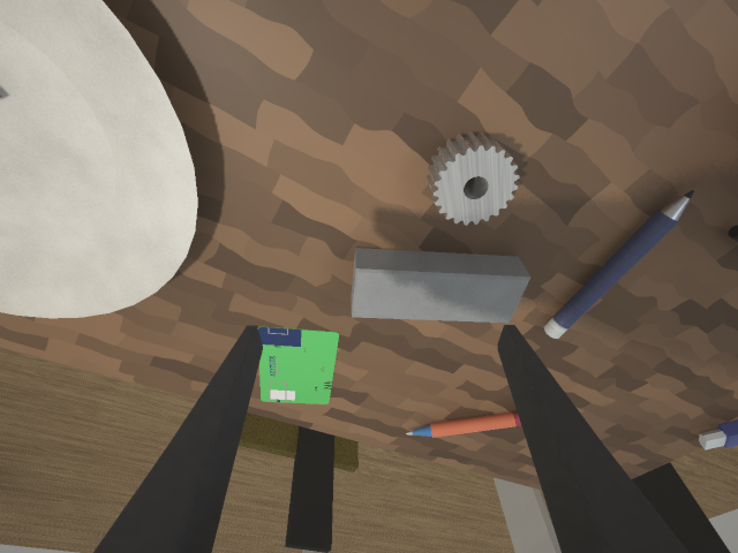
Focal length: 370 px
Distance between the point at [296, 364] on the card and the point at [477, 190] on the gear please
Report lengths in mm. ~175 millimetres
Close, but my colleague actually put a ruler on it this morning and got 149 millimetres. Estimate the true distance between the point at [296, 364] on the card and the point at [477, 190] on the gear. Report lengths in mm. 149 millimetres
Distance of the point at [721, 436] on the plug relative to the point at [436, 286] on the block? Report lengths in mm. ~308 millimetres
